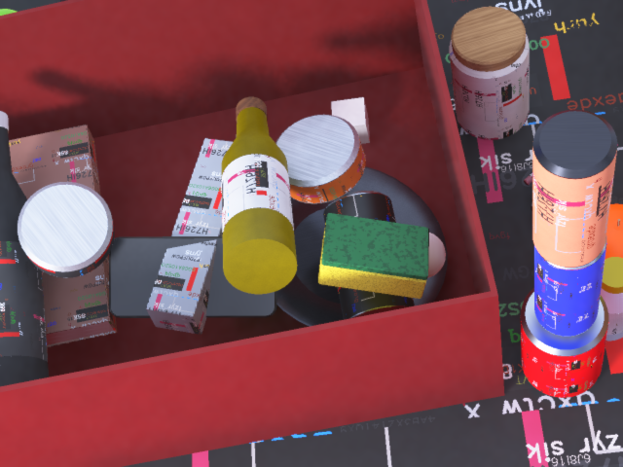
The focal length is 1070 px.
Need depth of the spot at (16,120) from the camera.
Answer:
Approx. 1.192 meters.
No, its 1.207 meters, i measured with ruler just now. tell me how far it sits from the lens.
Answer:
1.207 meters.
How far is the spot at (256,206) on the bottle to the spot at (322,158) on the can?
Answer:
Approx. 0.13 meters.
